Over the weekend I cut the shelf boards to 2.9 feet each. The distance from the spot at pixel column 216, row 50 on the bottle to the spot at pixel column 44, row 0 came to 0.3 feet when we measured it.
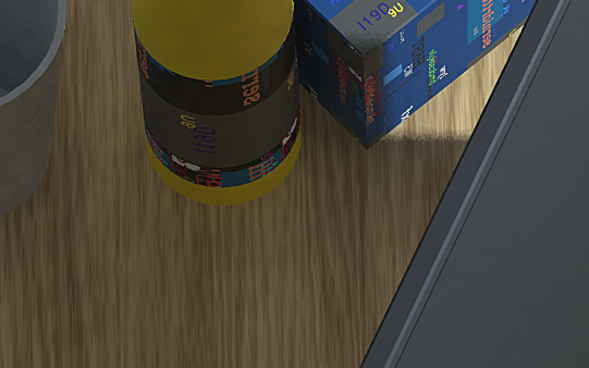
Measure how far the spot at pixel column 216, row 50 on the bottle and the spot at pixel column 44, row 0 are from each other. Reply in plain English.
The answer is 0.3 feet.
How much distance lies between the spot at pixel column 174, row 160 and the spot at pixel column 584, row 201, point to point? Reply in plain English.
1.1 feet
